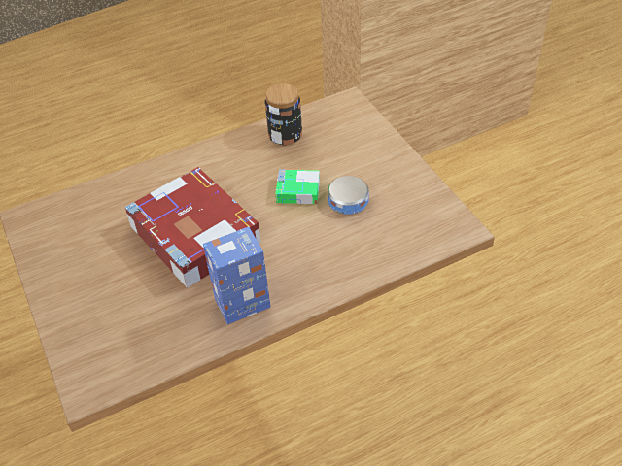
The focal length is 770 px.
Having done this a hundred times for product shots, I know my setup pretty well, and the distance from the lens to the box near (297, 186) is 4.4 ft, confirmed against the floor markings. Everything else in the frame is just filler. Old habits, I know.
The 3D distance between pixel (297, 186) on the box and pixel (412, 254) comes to 0.8 ft.
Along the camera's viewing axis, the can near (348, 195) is 4.3 ft out.
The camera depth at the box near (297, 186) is 4.4 ft.
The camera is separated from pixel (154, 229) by 4.1 ft.
